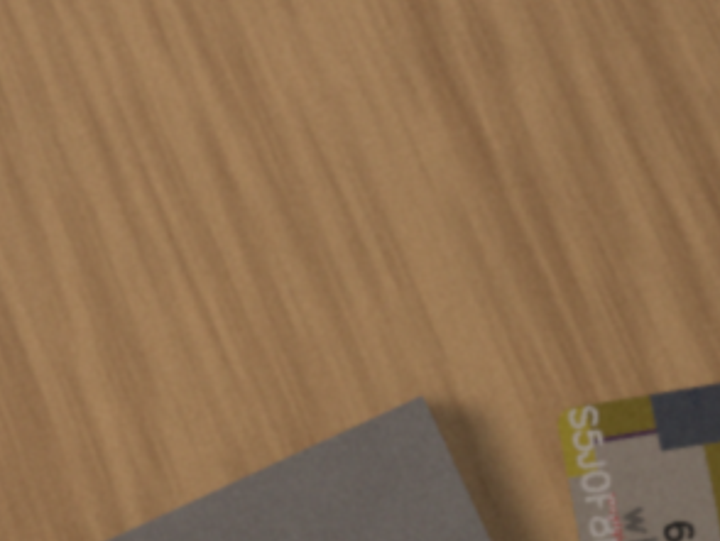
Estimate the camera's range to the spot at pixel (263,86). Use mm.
207
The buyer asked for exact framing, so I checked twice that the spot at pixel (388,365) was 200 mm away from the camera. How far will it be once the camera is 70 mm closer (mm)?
130
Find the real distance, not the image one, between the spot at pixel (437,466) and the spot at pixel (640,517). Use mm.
40
